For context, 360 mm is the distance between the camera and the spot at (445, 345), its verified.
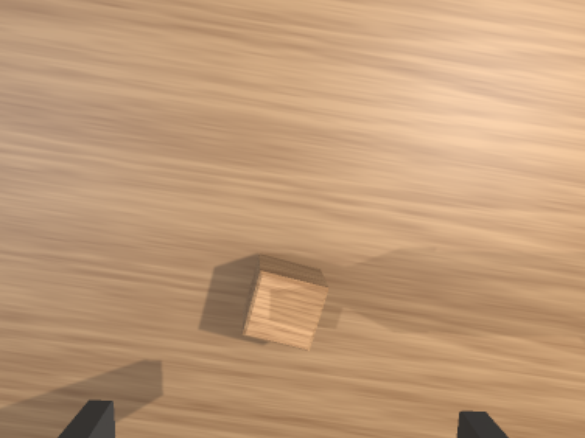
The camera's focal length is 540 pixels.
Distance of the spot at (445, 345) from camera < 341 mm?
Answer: No
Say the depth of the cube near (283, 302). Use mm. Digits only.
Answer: 303
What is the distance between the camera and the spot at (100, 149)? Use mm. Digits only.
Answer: 317
